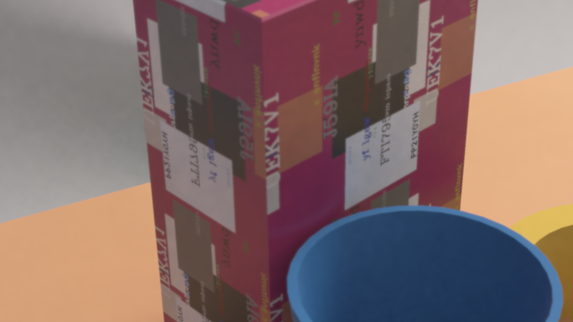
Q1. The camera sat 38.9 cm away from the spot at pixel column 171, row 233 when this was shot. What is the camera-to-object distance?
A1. That's given as 38.9 cm.

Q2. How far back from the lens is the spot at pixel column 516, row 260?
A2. The camera is 35.3 cm from the spot at pixel column 516, row 260.

